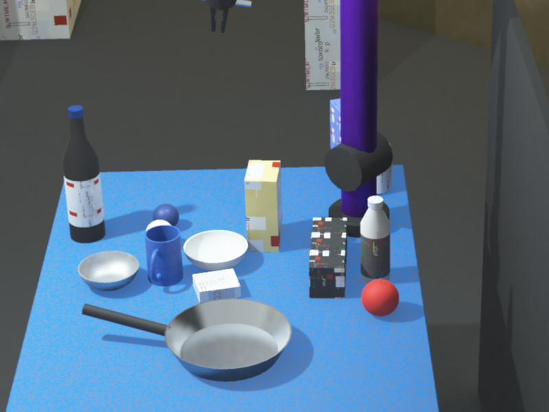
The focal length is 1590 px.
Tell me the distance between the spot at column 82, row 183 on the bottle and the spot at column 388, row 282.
0.69 meters
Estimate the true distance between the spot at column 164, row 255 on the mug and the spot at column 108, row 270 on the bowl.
0.15 meters
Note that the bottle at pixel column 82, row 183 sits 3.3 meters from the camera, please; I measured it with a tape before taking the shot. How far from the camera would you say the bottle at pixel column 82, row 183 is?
3.3 meters
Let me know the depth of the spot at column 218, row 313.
3.07 meters
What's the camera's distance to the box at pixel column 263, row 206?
3.26 meters
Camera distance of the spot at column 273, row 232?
3.29 meters
